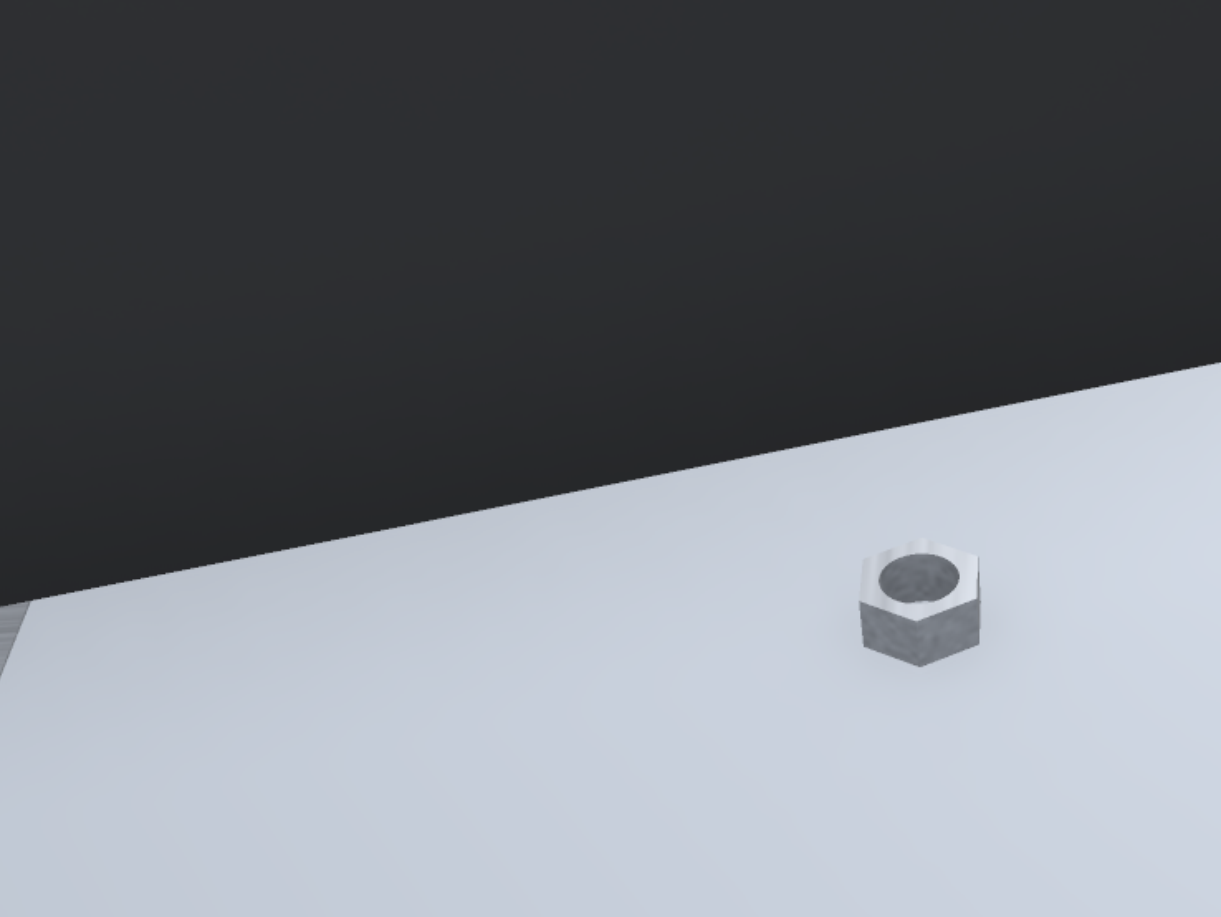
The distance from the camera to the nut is 269 mm.
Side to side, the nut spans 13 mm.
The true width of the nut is 13 mm.
